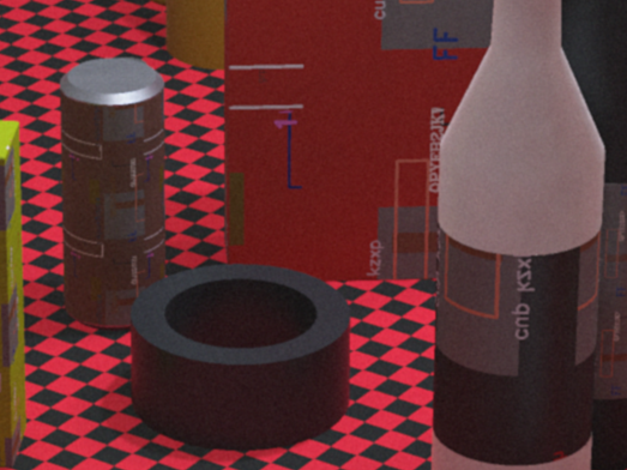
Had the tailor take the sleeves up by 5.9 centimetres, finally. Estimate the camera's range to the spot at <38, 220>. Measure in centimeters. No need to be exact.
around 229 centimetres
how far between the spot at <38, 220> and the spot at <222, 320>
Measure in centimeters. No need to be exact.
around 20 centimetres
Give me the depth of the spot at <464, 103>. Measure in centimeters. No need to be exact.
around 193 centimetres
